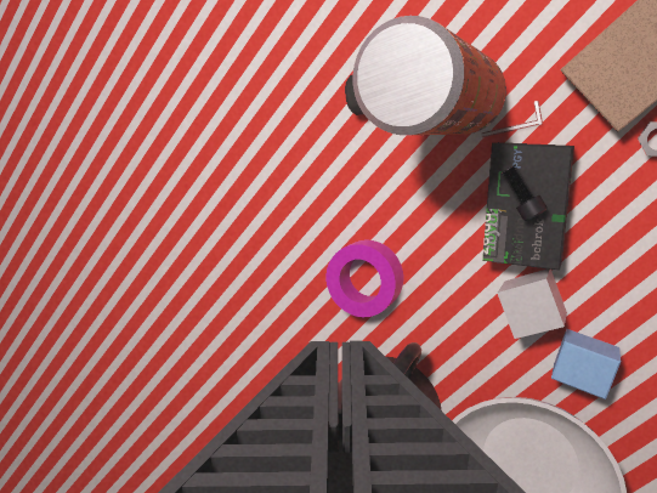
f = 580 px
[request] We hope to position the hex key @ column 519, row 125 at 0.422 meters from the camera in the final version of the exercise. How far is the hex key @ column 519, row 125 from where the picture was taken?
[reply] 0.363 meters.
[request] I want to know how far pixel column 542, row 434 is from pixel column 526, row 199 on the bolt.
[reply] 0.168 meters.
